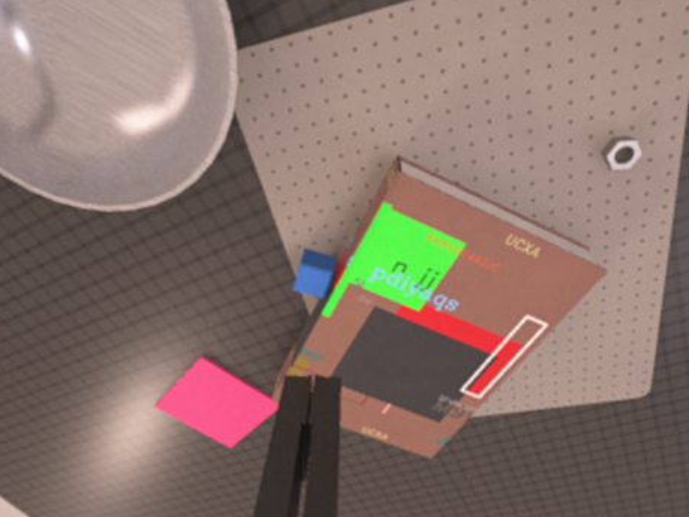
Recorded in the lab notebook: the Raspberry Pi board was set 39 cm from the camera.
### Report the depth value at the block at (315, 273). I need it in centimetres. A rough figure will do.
29 cm.

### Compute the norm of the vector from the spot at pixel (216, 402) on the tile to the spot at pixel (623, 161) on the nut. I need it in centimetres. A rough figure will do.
35 cm.

